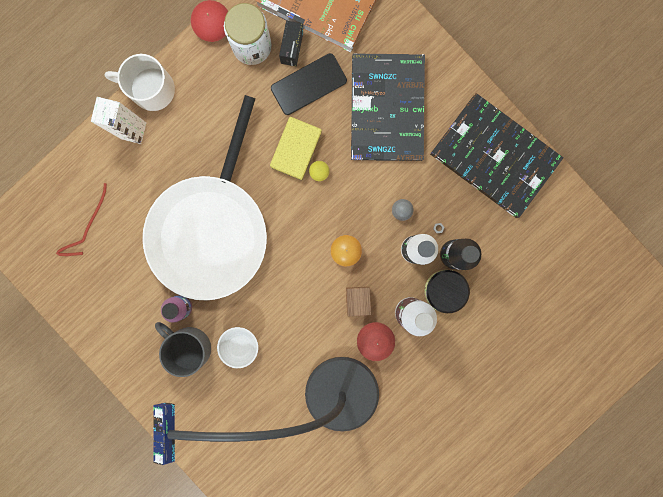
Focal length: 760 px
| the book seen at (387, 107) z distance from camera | 4.9 ft |
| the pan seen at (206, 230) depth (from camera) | 4.9 ft |
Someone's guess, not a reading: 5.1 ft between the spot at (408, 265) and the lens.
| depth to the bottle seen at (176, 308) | 4.6 ft |
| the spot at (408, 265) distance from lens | 5 ft |
